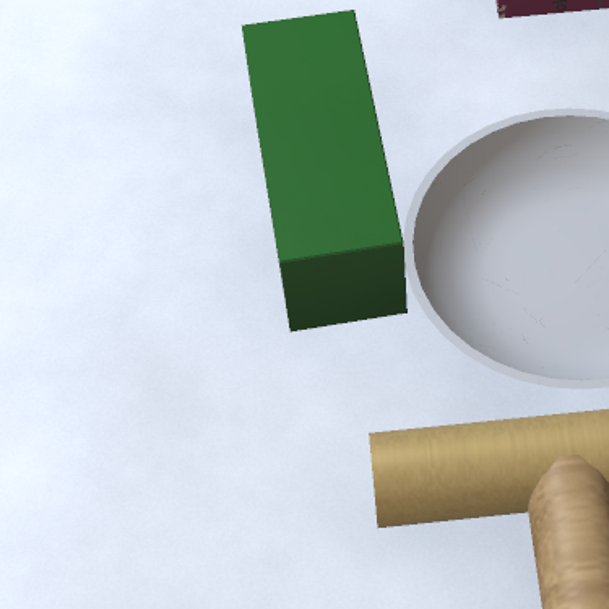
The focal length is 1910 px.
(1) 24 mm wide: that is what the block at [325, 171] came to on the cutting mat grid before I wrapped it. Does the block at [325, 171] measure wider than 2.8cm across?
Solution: No.
